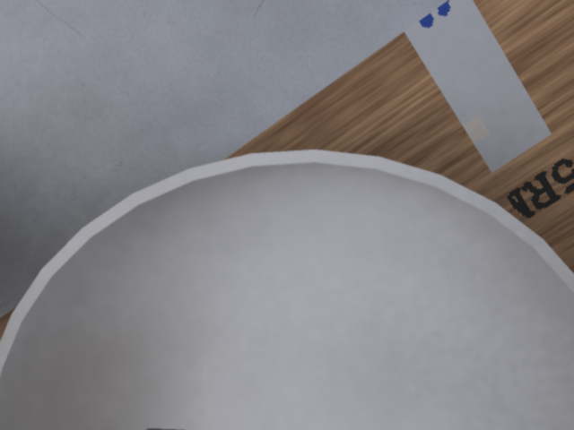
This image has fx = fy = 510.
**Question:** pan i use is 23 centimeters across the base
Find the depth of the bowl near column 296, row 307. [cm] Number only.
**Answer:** 17

